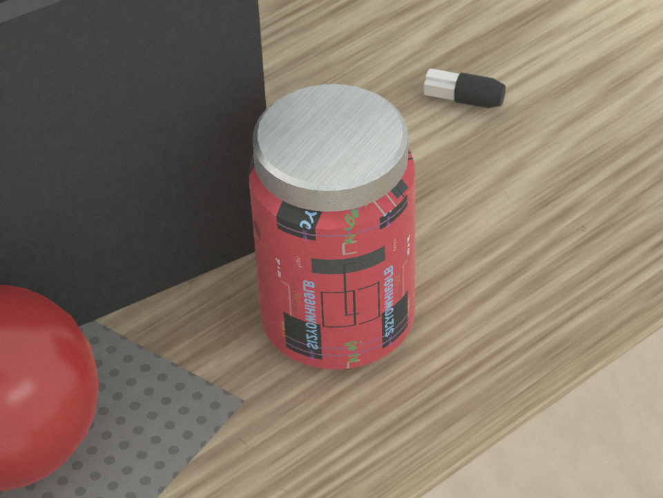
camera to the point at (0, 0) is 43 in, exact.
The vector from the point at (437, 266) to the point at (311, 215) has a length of 6 in.
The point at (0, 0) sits 43 in from the camera.
